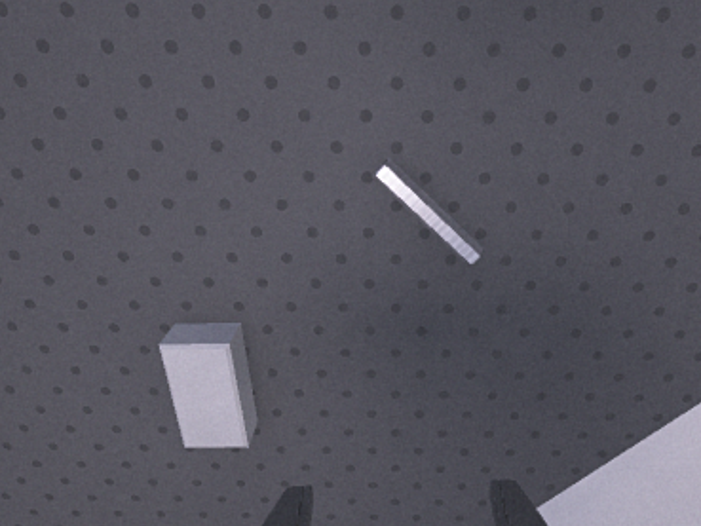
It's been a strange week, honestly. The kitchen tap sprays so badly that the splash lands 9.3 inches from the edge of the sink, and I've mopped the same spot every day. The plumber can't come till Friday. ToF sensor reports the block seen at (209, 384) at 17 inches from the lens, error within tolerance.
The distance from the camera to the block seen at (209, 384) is 17 inches.
